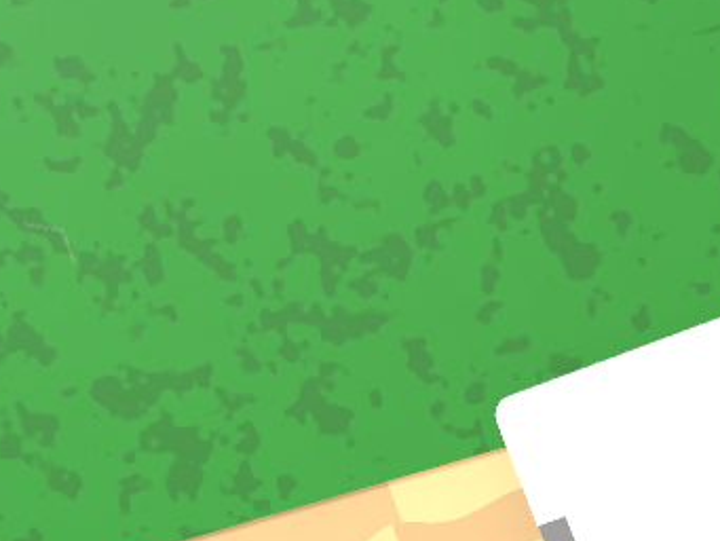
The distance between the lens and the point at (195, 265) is 24 centimeters.
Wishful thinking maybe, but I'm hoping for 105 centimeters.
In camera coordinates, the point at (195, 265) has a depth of 24 centimeters.
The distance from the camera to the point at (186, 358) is 24.2 centimeters.
